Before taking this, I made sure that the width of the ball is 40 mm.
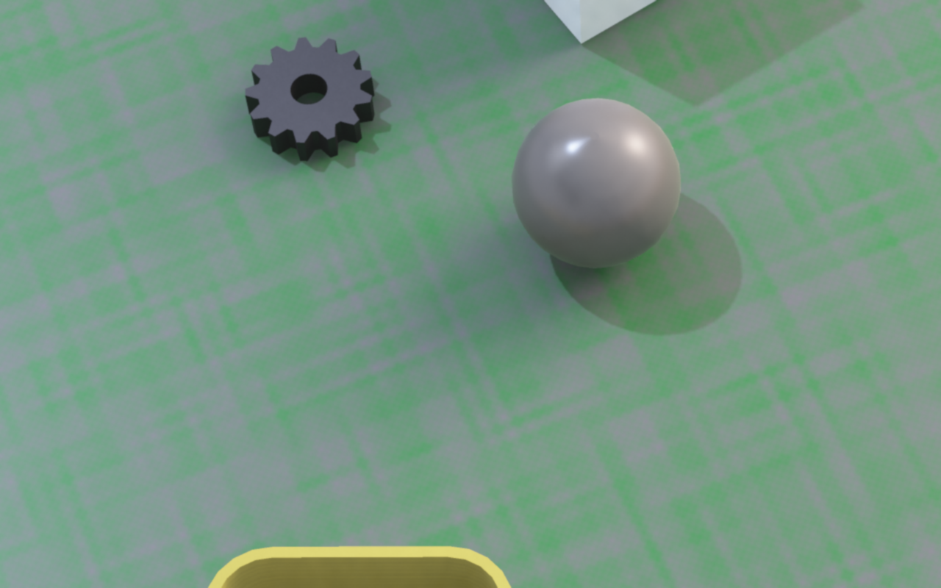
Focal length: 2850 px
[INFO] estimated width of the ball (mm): 40
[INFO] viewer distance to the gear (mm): 715
